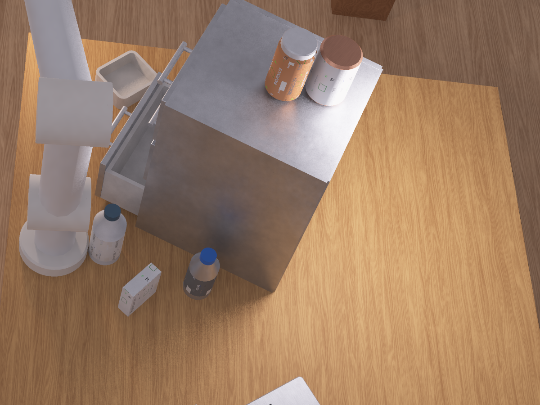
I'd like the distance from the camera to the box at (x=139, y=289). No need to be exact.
204 cm

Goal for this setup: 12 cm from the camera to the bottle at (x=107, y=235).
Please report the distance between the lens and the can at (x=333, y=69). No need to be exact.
185 cm

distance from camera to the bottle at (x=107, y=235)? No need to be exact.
205 cm

